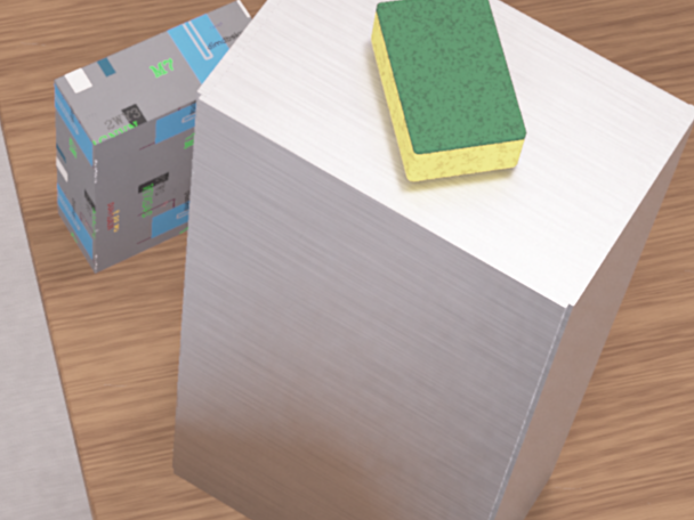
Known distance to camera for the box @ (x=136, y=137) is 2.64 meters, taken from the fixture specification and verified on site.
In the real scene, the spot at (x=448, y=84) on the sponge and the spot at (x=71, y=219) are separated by 0.91 meters, point to point.
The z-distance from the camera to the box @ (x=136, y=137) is 2.64 meters.
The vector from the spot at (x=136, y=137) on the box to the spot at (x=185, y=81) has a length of 0.08 meters.
